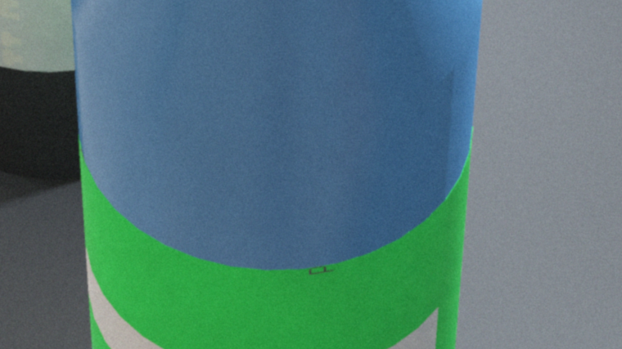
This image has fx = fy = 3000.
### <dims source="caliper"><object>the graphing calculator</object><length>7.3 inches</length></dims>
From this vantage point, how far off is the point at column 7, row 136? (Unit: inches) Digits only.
30

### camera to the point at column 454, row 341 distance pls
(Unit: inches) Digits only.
24.3

